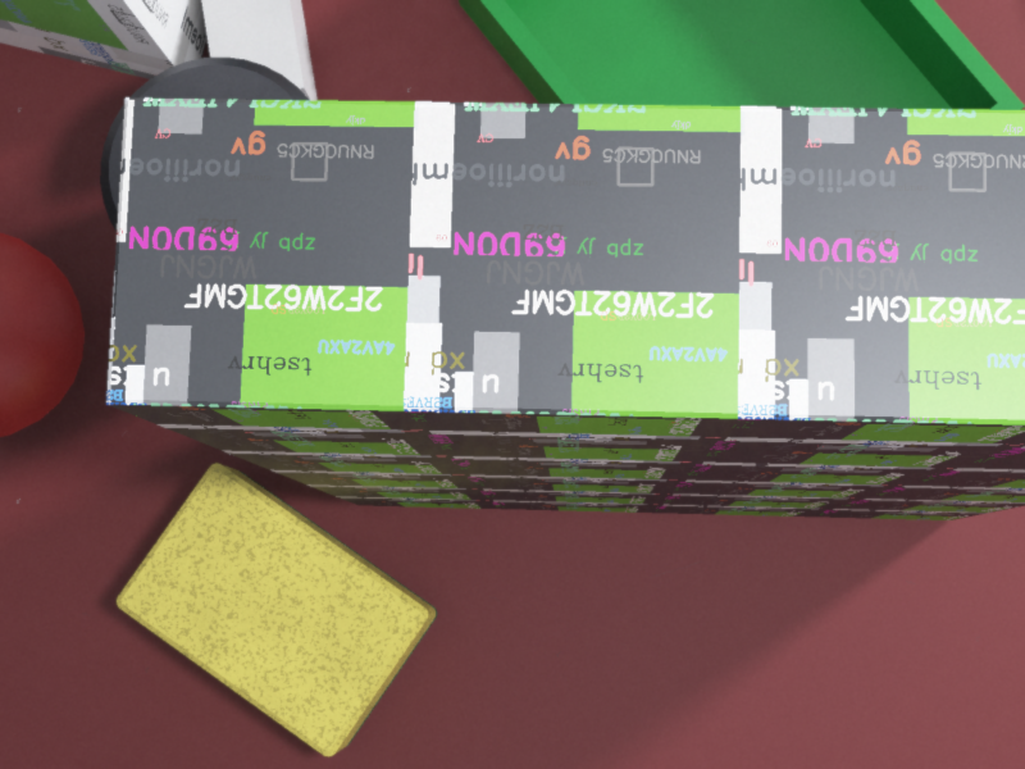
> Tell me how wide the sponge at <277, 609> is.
63 mm
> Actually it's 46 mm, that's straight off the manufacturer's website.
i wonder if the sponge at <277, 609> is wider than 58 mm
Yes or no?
no
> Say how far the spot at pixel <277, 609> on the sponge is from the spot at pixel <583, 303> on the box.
224 mm
